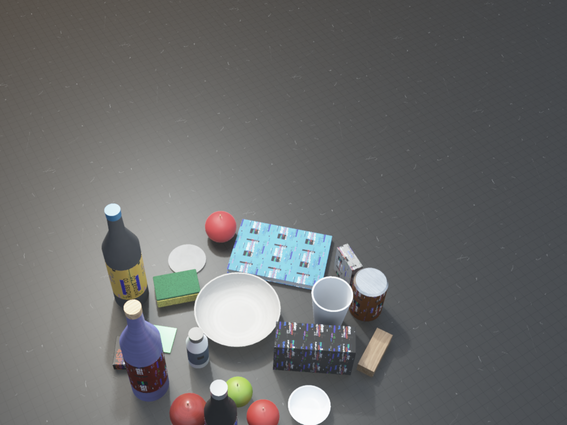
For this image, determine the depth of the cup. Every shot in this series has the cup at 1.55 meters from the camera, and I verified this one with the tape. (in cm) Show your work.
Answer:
Depth ≈ 155.0 cm (your figure)
So the depth is 155.0 cm.
